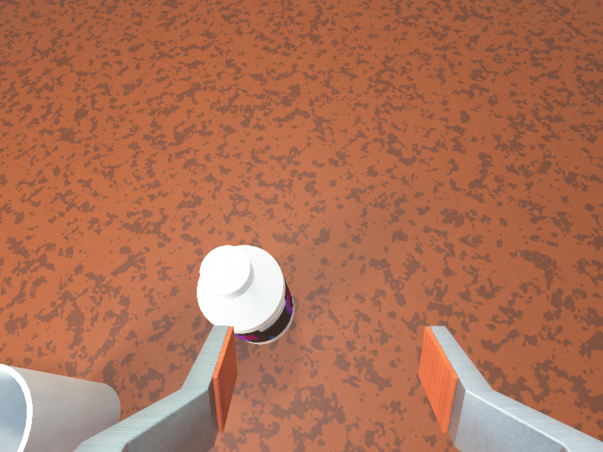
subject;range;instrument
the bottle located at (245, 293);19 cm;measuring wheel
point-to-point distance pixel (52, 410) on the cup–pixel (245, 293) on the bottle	12.4 cm
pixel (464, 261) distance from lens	29.1 cm
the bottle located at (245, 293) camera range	19 cm
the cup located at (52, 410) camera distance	18.7 cm
